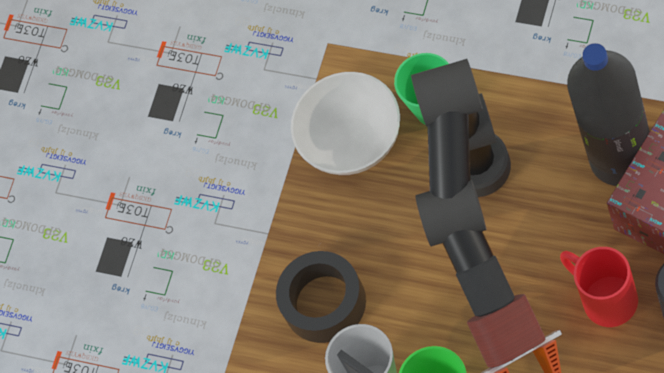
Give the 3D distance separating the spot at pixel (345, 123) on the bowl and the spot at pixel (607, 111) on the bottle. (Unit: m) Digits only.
0.46
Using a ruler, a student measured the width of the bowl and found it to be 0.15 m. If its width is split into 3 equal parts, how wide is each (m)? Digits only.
0.05
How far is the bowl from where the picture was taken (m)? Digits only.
3.73
